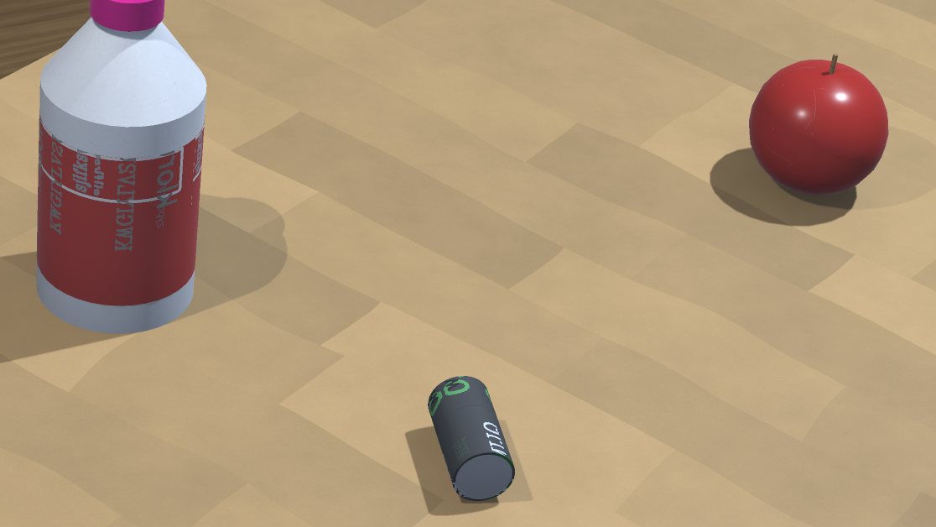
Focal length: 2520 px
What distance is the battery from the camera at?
1016 millimetres
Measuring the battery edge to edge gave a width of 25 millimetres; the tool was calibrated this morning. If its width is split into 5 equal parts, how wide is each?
5 millimetres
